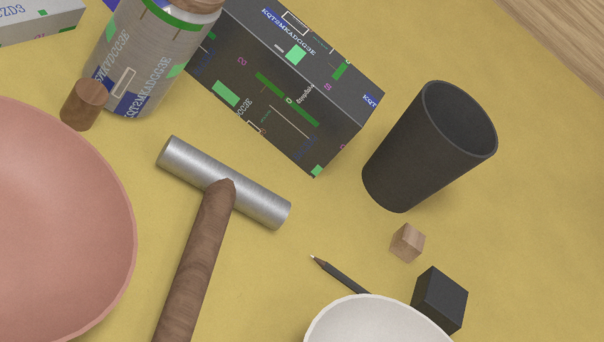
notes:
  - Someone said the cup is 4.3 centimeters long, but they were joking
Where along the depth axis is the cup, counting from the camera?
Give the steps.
True size ≈ 13.0 cm
Edge pixels: (376, 202), (477, 102)
Apparent size = sqrt((477 - 376)^2 + (202 - 102)^2) = 142 px
Focal length ≈ 840 px
Depth = focal length * true size / apparent size = 840 * 13.0 / 142 = 76.9 cm
